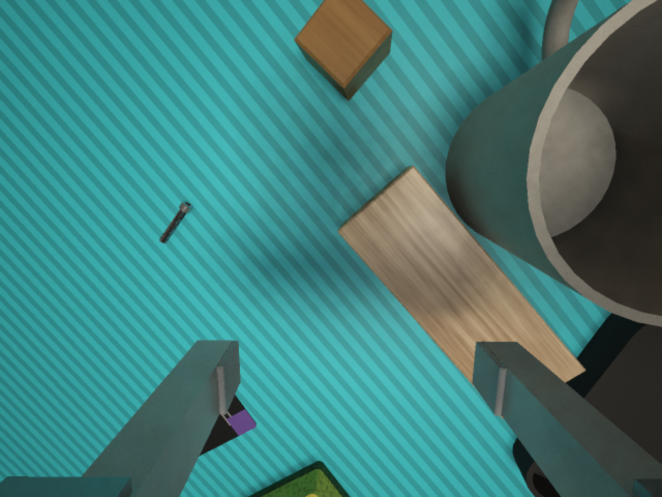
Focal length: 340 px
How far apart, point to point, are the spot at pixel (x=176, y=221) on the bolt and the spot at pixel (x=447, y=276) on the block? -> Roughly 16.7 cm in a straight line.
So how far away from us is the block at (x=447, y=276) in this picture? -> It's roughly 17.2 cm from the lens.
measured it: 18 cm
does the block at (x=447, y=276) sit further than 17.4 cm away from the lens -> Yes.
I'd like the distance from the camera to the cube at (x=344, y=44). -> 16.3 cm.
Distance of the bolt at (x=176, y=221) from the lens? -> 22.5 cm.
